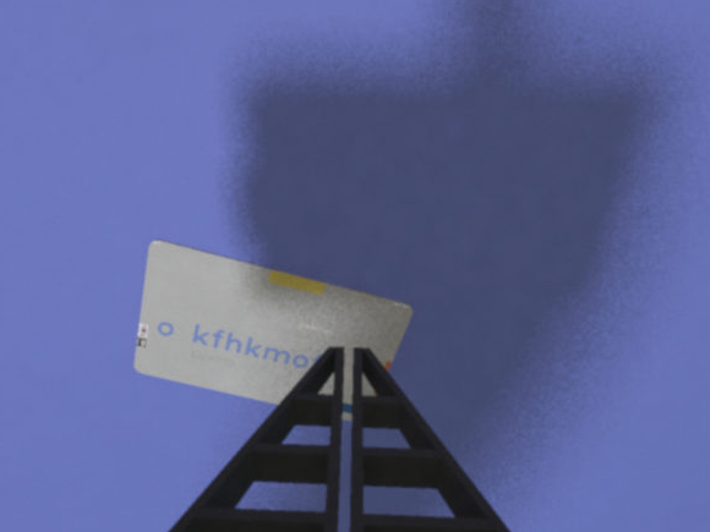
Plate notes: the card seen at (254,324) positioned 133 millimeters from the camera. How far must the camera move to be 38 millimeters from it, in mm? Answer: 95 millimeters
